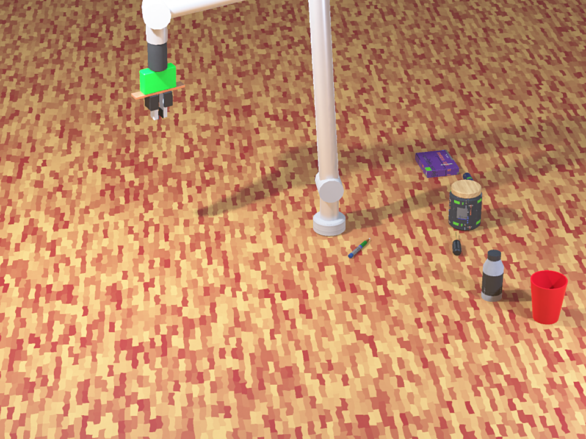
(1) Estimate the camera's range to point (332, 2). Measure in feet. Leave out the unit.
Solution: 15.8
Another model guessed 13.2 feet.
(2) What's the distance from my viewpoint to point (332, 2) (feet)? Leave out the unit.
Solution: 15.8
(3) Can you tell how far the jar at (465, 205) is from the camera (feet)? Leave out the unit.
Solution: 11.1
